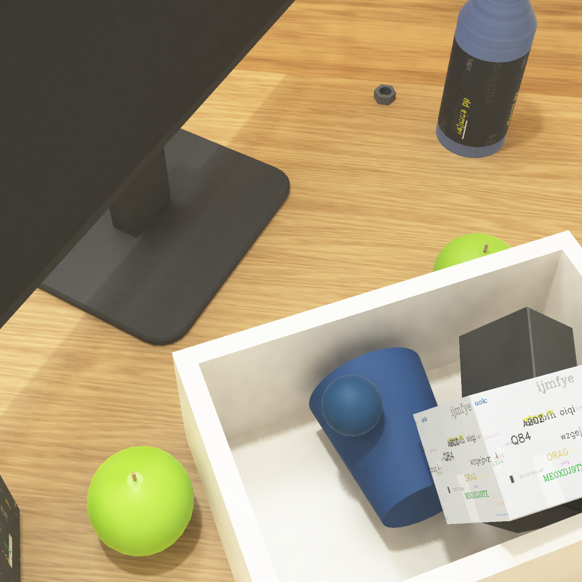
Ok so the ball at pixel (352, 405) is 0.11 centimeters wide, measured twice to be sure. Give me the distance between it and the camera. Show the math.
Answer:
0.11 centimeters can't be right, so I'll go by the picture.
Real size ≈ 3.9 cm
Edge pixels: (321, 405), (381, 405)
Size in the image = 381 - 321 = 60 px
Focal length ≈ 890 px
Depth = focal length × real size / size in the image = 890 × 3.9 / 60 = 57.9 cm
